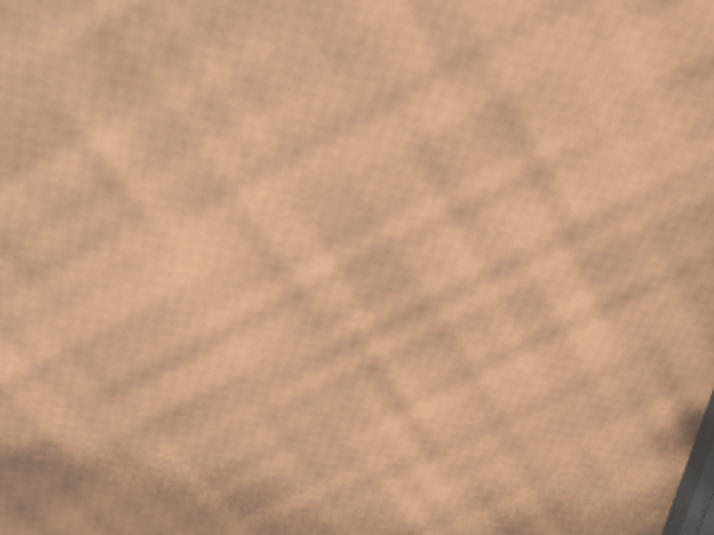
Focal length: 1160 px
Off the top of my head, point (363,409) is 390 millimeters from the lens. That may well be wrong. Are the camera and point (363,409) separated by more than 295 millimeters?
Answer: No.
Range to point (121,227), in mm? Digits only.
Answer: 154
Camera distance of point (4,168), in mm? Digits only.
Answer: 147
